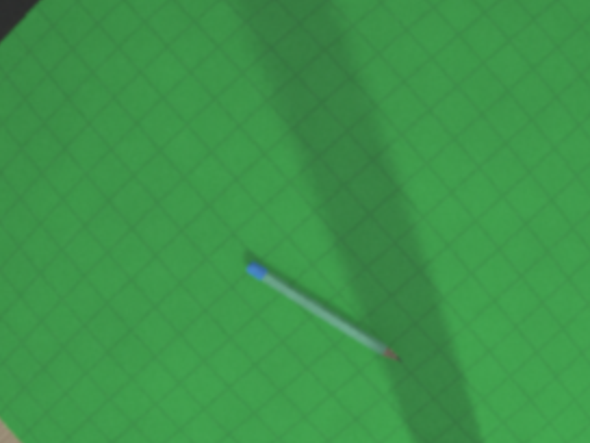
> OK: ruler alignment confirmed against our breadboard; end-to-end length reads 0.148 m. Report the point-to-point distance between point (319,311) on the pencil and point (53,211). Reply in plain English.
Somewhere around 0.194 m.
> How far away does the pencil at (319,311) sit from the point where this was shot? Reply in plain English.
I'd estimate 0.382 m.
